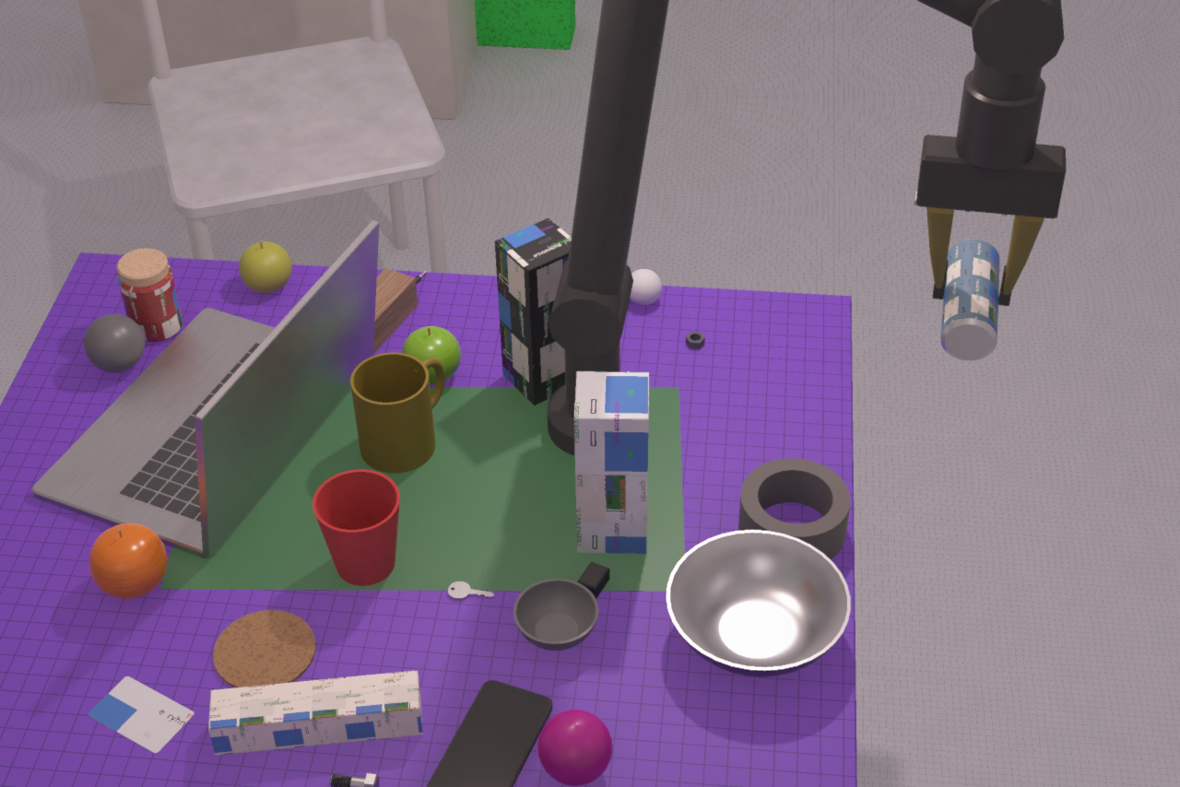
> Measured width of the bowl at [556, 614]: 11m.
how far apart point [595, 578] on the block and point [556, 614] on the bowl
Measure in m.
Roughly 0.05m.
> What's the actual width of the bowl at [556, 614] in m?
That 11m doesn't fit this picture. I'd estimate 0.08m.
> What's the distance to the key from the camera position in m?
Roughly 1.71m.
